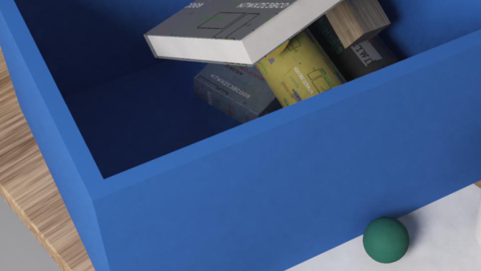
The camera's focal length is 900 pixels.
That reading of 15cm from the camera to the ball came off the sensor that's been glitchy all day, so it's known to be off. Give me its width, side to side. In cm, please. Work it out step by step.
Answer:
Depth: about 81.3 cm
Edges: (362, 240), (409, 240)
Apparent size = 409 - 362 = 47 px
Real size = depth * apparent size / focal length = 81.3 * 47 / 900 = 4.2 cm
